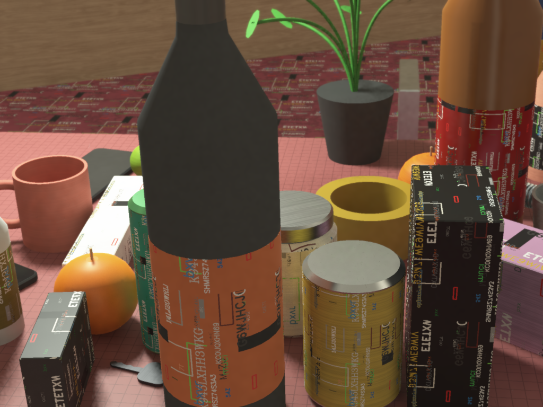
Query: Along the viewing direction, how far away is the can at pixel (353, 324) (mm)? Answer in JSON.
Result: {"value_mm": 614}
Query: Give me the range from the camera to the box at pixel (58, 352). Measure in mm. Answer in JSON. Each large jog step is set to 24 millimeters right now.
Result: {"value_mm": 621}
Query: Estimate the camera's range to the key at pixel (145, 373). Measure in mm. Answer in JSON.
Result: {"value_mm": 701}
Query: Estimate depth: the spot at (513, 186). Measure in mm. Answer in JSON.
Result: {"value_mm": 820}
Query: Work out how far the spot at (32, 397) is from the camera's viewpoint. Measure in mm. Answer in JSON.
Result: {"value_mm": 630}
